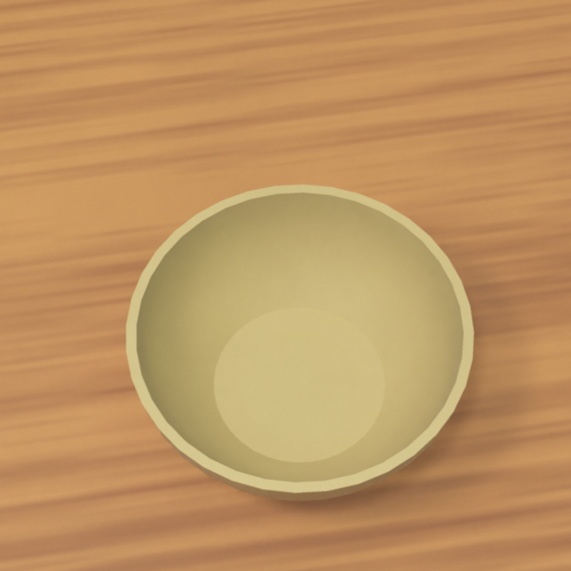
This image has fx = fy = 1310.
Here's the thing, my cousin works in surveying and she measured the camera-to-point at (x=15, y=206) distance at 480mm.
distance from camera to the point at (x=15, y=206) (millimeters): 480
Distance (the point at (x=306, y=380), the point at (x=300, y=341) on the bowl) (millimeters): 15
